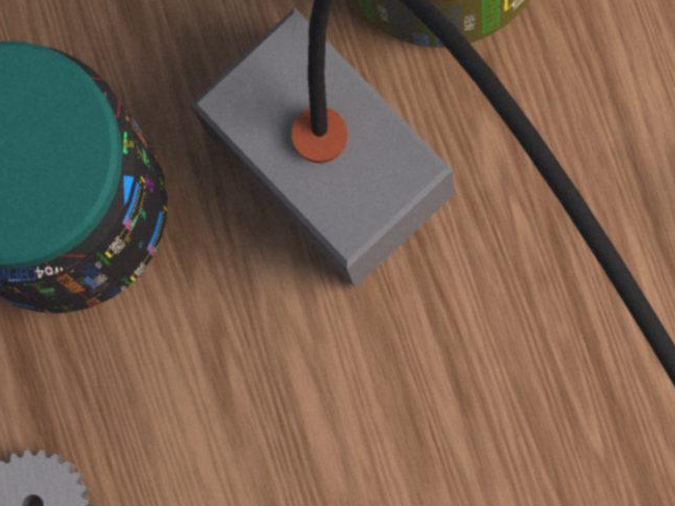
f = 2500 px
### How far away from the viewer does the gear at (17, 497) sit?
0.95 m

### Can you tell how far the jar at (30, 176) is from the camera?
0.86 m

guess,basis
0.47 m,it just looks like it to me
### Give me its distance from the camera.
0.86 m

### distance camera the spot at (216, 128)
0.92 m

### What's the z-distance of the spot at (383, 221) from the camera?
0.91 m

